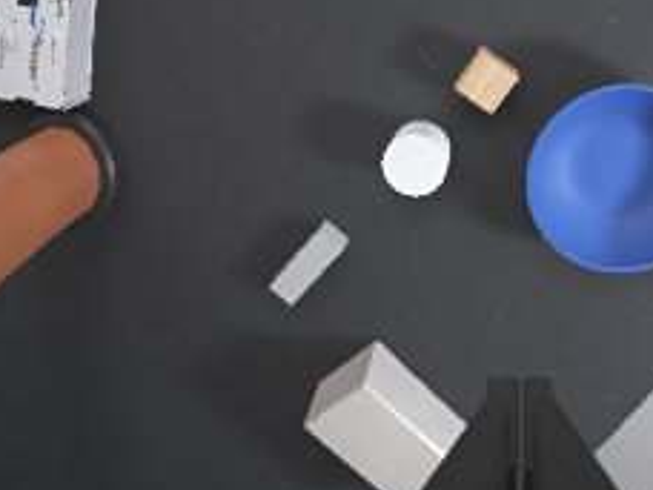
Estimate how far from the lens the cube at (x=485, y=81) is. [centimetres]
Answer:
Looks like 38.4 centimeters.
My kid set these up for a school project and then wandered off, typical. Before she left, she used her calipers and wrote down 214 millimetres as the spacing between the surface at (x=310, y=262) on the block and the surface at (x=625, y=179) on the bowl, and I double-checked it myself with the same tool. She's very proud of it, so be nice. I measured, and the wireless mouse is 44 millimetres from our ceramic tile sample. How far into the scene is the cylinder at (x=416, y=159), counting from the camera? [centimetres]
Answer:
The camera is 40.7 centimeters from the cylinder at (x=416, y=159).
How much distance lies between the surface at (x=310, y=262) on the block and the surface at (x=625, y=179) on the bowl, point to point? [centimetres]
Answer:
No need to estimate: it's 21.4 centimeters.
